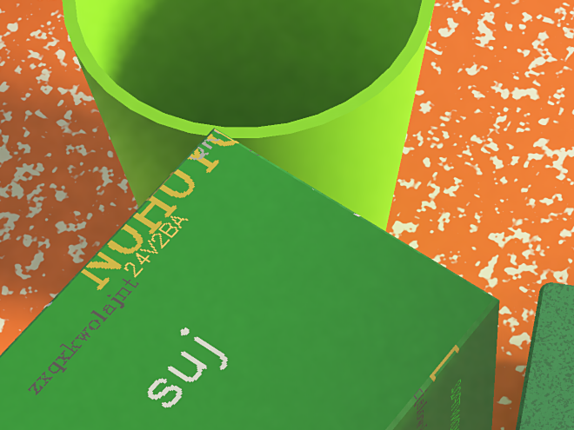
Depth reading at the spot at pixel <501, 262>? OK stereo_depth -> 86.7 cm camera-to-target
86.7 cm
